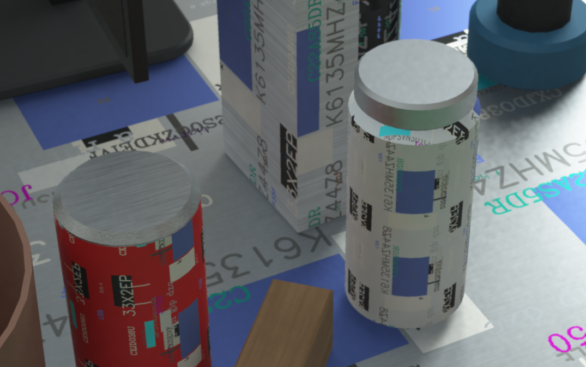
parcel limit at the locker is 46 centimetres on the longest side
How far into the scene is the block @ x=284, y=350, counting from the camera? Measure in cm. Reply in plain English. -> 67.6 cm, roughly.
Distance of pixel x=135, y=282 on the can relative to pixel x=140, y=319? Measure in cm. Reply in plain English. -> They're about 2.3 cm apart.
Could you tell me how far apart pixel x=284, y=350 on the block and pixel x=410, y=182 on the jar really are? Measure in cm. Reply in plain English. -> They're about 9.9 cm apart.
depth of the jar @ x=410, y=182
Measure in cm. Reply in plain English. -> It's roughly 67.8 cm from the lens.
